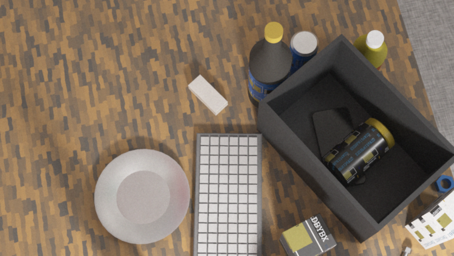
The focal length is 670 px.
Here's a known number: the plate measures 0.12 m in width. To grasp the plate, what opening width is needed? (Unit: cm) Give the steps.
Physical size ~ 12.0 cm, as given
No estimate is needed, so the answer is 12.0 cm.
